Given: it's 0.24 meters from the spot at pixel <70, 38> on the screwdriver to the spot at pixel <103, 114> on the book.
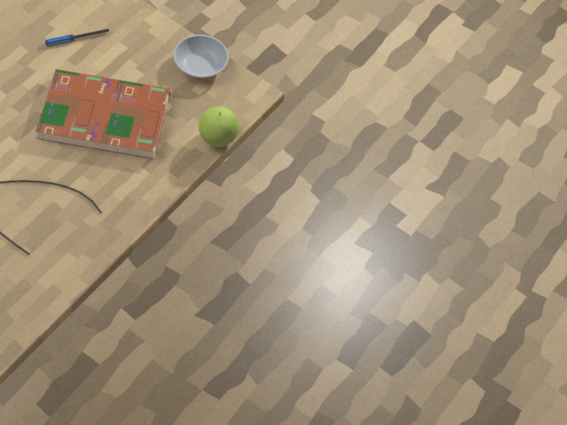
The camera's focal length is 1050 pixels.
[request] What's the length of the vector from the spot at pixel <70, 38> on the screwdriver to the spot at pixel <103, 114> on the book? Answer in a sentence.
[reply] I get 0.24 meters.
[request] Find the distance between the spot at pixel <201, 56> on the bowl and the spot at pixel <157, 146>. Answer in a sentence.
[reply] It comes to 0.27 meters.
